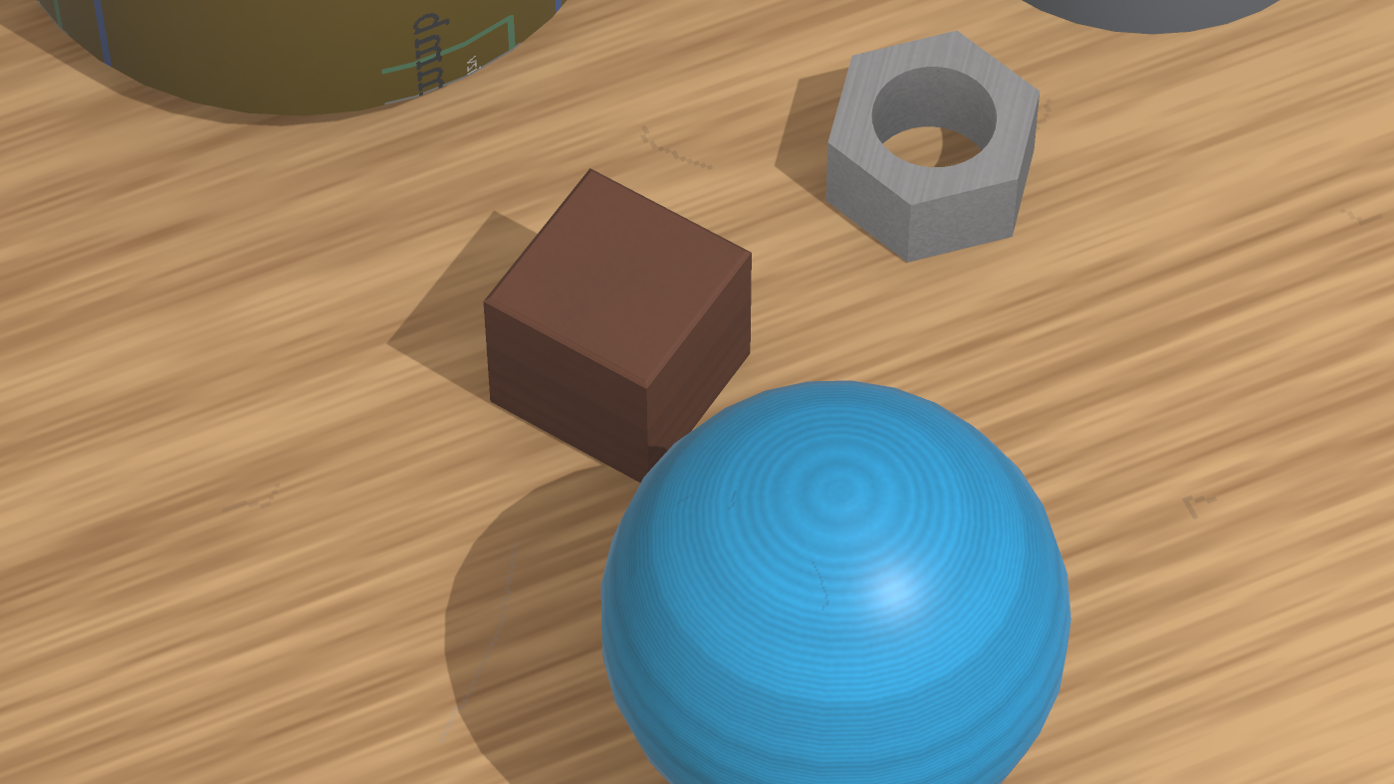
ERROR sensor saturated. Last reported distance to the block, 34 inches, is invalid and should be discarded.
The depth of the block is 24 inches.
